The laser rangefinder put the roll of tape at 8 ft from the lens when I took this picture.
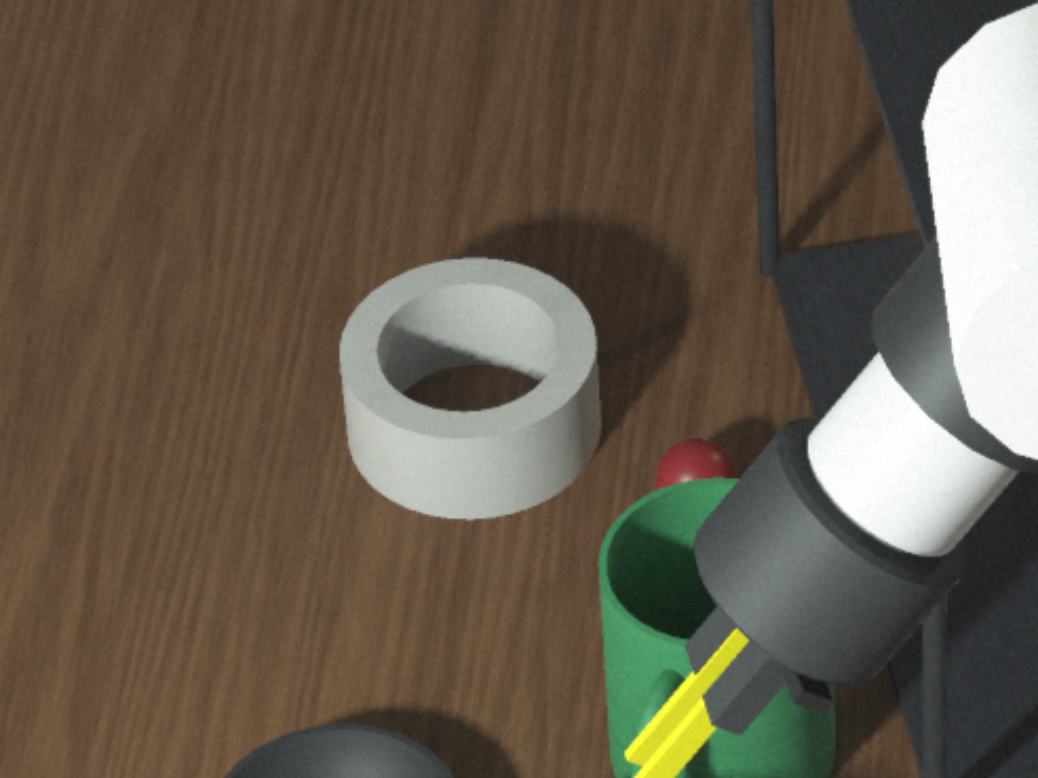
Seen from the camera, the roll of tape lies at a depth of 8 ft.
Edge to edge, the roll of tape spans 0.3 ft.
